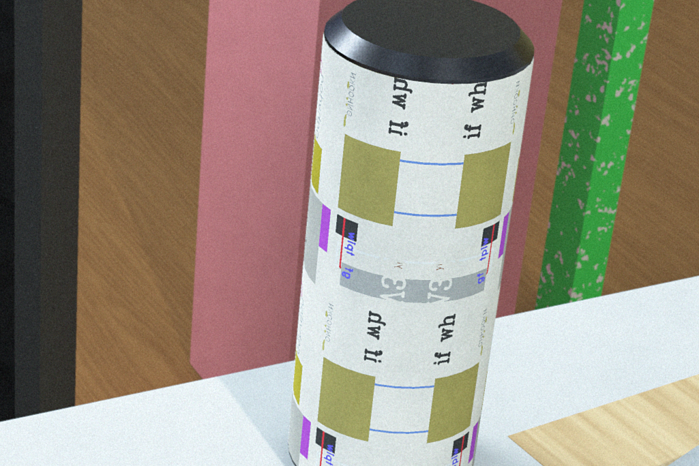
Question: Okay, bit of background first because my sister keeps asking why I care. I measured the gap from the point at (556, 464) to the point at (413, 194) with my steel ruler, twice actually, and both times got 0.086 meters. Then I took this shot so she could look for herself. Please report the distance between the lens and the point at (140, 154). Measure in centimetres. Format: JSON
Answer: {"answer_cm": 183.6}

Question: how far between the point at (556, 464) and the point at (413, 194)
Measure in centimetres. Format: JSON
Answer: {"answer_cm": 8.6}

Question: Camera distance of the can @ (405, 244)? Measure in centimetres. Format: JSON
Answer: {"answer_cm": 32.8}

